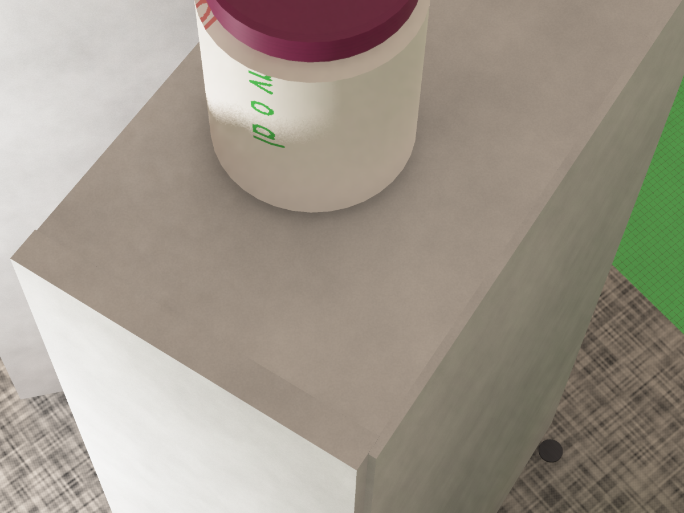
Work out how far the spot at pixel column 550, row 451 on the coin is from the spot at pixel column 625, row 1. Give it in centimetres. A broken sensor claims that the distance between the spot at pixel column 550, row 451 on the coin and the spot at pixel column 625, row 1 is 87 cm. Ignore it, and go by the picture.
roughly 64.6 cm

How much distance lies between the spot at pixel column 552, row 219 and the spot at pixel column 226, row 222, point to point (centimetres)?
That's roughly 14.2 cm.

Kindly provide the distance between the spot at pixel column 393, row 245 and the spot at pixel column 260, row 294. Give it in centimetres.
It comes to 5.6 cm.

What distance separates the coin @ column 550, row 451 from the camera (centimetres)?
Its depth is about 120.2 cm.

